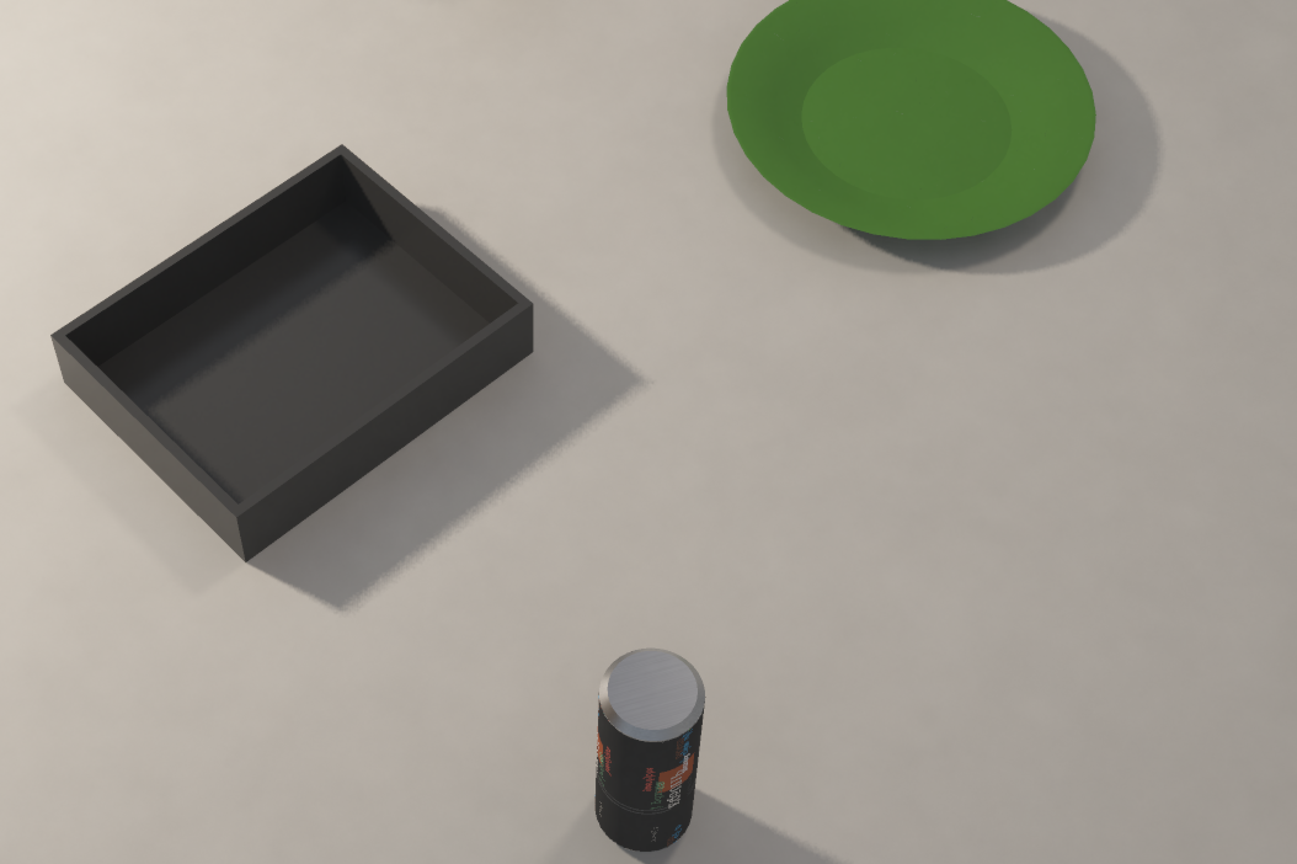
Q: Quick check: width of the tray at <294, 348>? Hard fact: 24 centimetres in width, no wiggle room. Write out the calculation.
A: Physical span = 24.0 cm (your figure)
There's nothing to calculate: the width is 24.0 cm.
